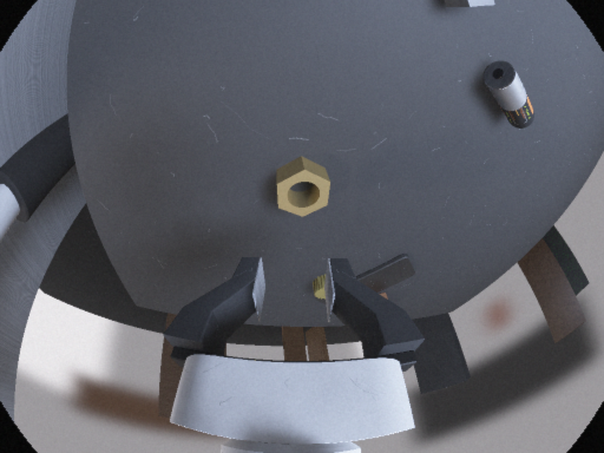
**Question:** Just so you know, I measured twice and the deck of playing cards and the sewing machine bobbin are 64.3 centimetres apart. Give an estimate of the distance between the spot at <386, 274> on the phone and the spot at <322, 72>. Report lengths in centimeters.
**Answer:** 27.1

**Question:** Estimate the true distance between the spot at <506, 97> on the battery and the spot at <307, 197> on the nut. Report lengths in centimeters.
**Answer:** 19.4

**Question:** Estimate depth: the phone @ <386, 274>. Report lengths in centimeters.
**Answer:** 29.5

